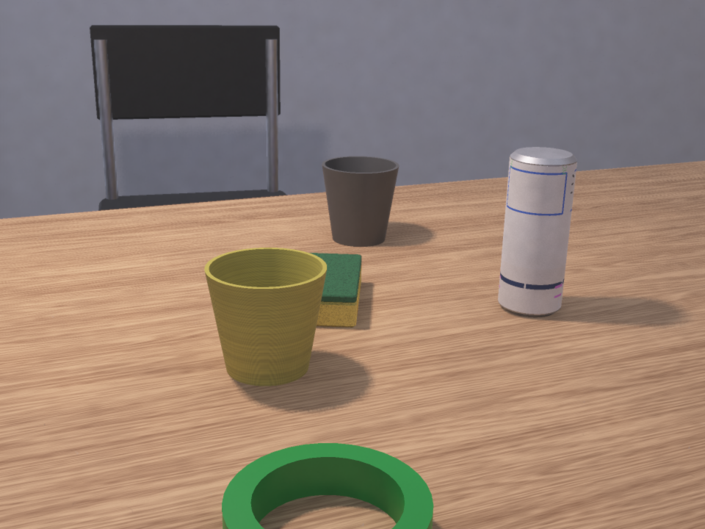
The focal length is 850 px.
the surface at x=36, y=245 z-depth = 85.5 cm
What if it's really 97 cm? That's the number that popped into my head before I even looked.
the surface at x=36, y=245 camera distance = 85.5 cm
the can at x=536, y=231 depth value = 67.4 cm
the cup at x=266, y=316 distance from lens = 55.3 cm
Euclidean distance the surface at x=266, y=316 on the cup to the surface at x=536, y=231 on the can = 24.4 cm
